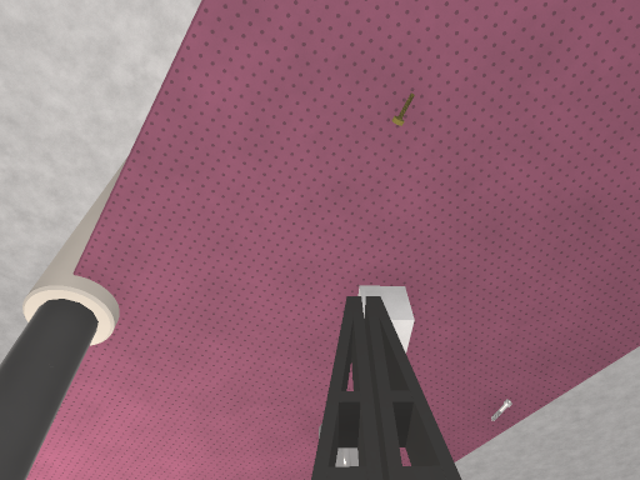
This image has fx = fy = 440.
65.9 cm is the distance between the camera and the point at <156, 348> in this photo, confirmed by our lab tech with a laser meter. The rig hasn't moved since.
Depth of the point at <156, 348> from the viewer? 65.9 cm
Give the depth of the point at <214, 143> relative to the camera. approx. 47.3 cm
